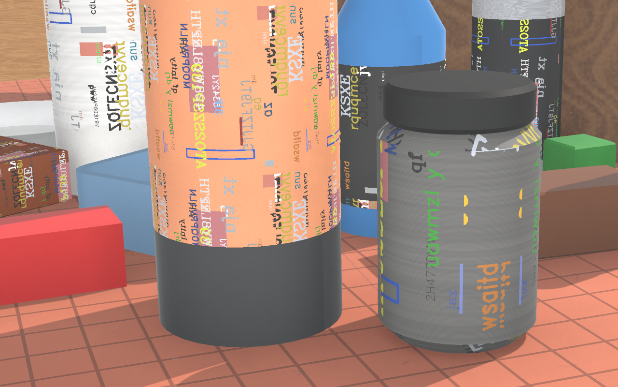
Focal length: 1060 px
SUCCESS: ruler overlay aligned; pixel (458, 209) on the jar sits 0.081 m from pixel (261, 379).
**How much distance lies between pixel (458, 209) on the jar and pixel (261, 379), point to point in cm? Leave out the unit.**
8.1

